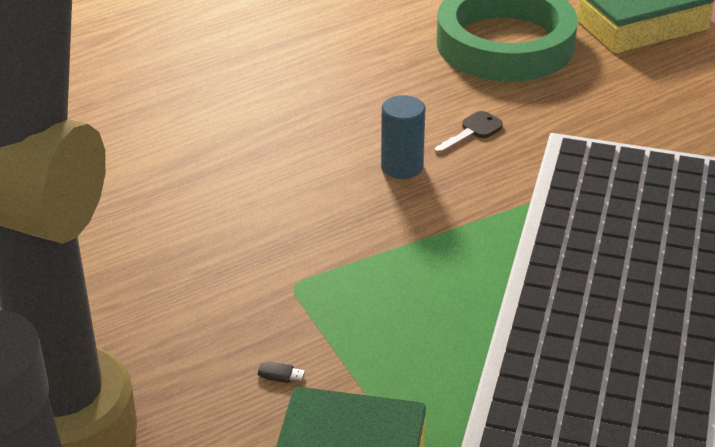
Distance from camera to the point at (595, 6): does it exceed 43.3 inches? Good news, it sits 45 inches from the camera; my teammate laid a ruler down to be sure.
Yes
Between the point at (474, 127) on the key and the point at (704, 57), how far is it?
It comes to 8.7 inches.
